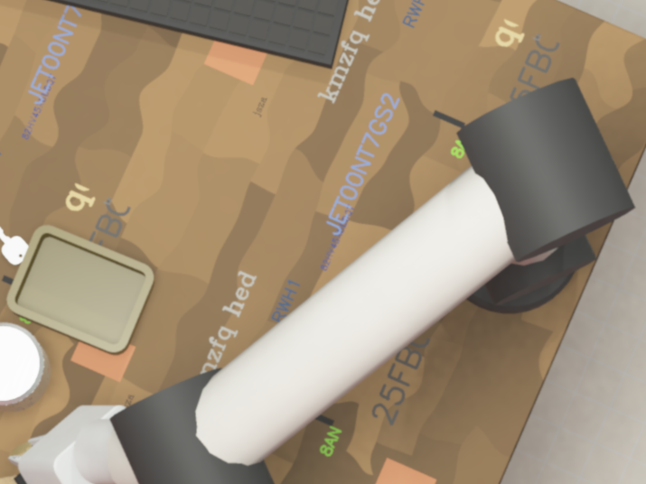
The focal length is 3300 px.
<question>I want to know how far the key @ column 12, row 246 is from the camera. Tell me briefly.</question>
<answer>In camera coordinates, the key @ column 12, row 246 has a depth of 306 cm.</answer>
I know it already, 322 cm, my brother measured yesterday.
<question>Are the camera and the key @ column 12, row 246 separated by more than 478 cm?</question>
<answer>no</answer>
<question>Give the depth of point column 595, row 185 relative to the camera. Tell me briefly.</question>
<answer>Seen from the camera, point column 595, row 185 lies at a depth of 261 cm.</answer>
